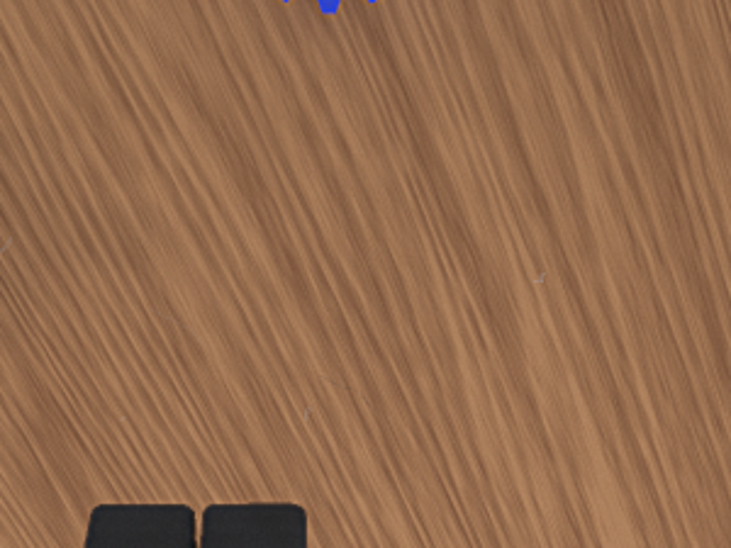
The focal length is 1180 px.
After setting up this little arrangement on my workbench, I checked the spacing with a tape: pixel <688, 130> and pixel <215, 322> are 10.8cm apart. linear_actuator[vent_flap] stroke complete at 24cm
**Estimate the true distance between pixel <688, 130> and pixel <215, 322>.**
A string stretched from pixel <688, 130> to pixel <215, 322> would measure 10.8cm.

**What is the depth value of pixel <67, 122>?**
The z-distance from the camera to pixel <67, 122> is 24.2cm.

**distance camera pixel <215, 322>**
Along the camera's viewing axis, pixel <215, 322> is 26.1cm out.

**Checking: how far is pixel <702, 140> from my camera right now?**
The distance between the lens and pixel <702, 140> is 23.9cm.

